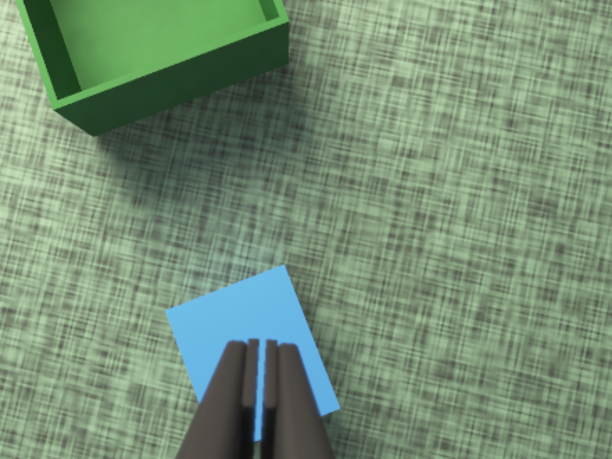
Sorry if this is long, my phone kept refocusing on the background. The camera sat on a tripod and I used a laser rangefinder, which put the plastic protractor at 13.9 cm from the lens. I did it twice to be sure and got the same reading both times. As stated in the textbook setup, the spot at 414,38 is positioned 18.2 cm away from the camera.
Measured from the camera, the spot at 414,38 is 18.2 cm away.
